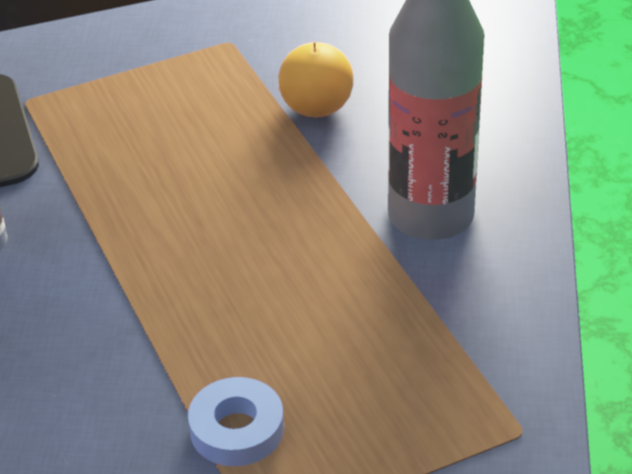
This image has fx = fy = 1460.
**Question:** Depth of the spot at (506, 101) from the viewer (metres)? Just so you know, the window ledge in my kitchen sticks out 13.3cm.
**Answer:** 1.393 m

